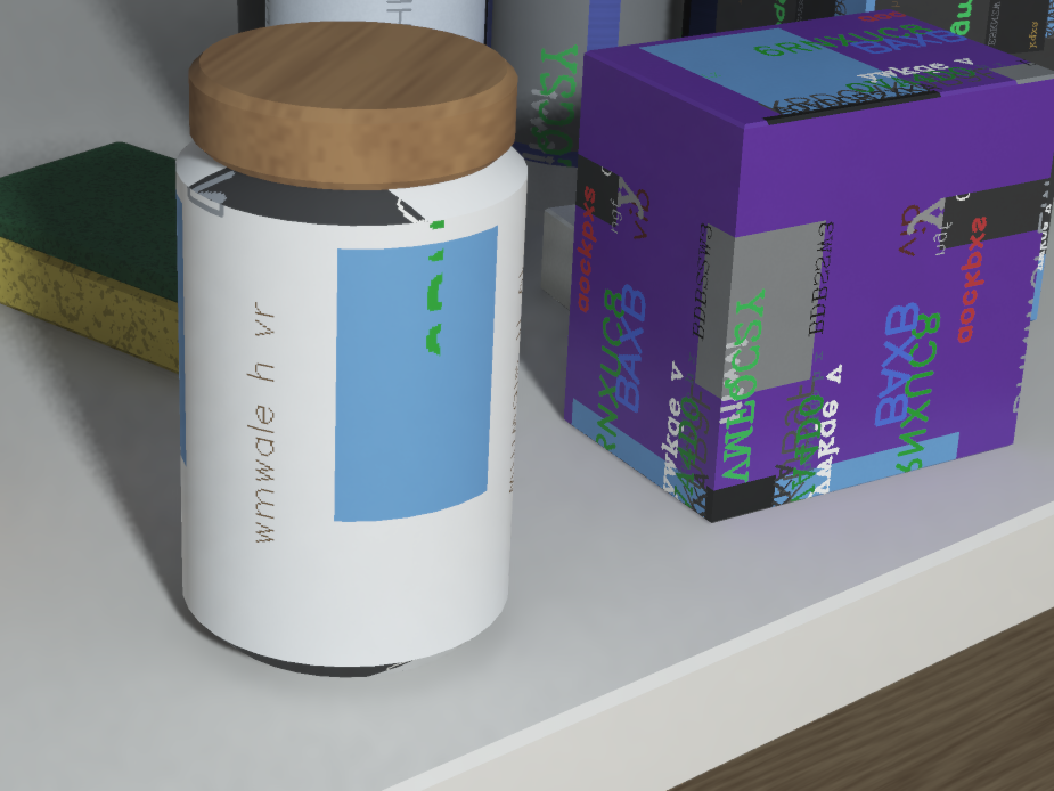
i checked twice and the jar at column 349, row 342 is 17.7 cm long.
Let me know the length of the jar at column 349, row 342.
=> 17.7 cm
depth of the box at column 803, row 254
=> roughly 71.5 cm
